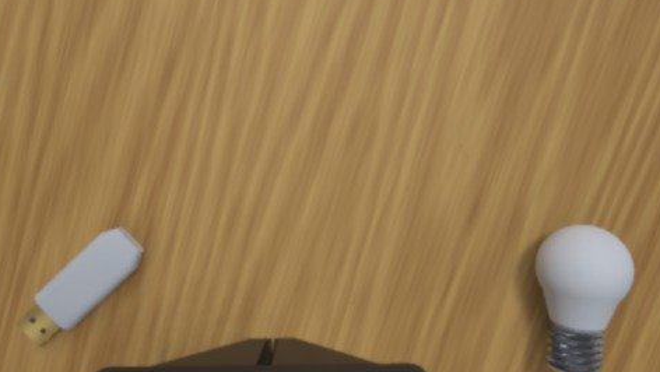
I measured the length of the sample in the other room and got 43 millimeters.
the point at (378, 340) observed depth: 195 millimeters
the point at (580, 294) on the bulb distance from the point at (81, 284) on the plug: 166 millimeters
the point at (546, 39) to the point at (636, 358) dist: 121 millimeters
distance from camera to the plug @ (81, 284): 180 millimeters
